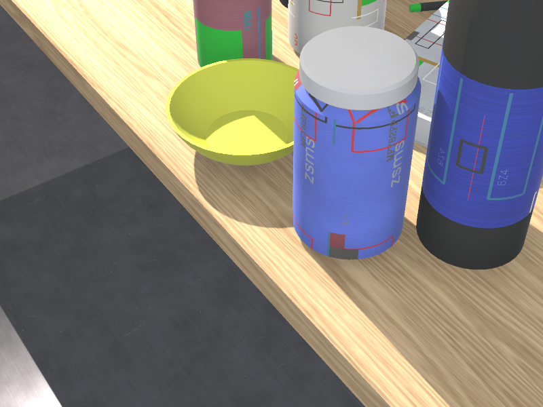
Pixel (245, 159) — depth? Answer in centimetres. 63.2 centimetres
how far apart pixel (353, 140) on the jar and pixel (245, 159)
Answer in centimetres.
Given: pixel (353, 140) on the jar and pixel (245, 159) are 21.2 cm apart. 21.2 centimetres
